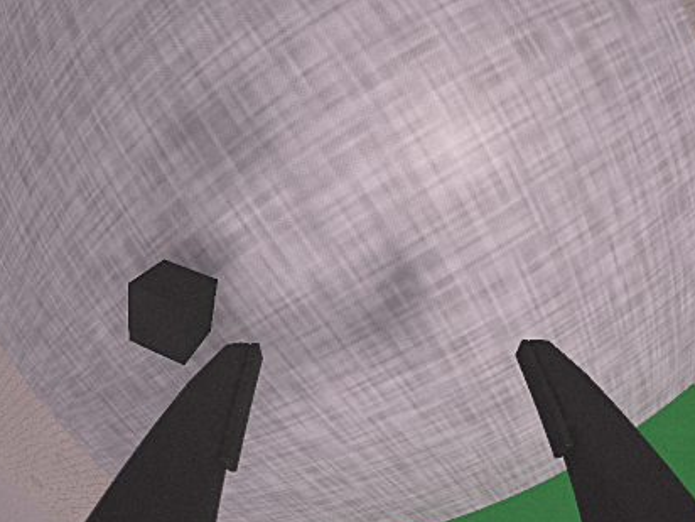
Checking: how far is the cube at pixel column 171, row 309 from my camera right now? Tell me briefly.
17.2 cm from the camera.
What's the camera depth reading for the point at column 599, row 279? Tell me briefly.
Around 18.9 cm.
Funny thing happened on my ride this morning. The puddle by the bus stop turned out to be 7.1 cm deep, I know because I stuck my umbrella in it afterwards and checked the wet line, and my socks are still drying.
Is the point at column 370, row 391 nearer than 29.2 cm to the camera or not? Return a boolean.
True
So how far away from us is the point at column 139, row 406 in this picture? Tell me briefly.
It's about 26 cm away.
